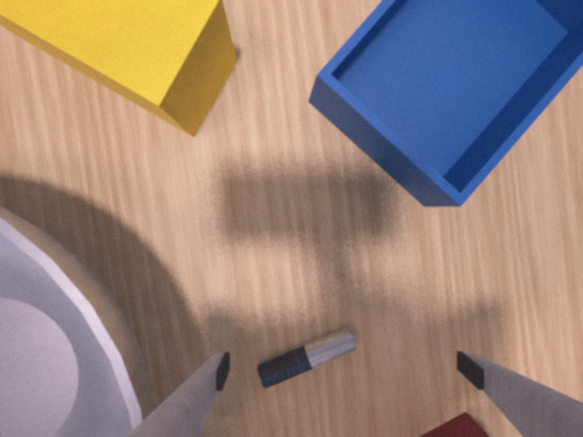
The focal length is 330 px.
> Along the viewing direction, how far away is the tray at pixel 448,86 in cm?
15 centimeters
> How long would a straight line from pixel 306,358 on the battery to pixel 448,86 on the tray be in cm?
13.8 centimeters
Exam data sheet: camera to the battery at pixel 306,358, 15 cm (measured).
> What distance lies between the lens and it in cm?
15 centimeters
